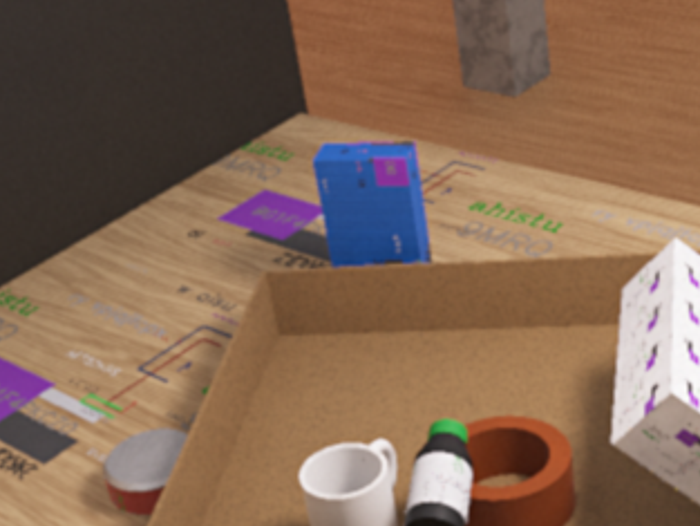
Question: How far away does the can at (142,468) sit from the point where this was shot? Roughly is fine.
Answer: 1.25 m.

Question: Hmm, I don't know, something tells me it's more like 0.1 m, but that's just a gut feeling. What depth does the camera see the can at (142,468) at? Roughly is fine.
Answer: Roughly 1.25 m from the viewpoint.

